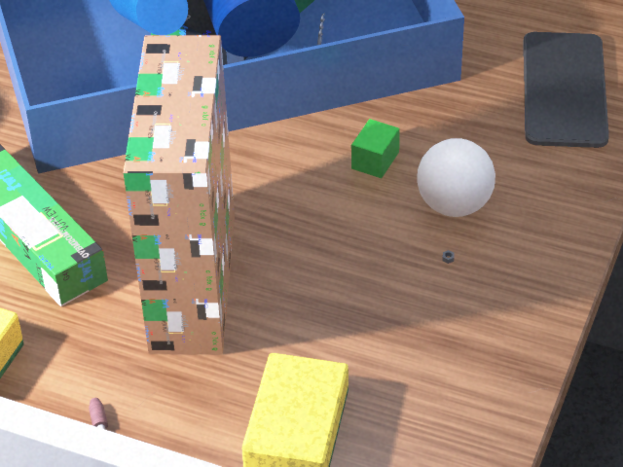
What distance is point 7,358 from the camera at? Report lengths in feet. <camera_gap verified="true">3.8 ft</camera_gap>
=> 3.8 ft
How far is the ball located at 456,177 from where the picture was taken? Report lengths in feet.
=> 4 ft
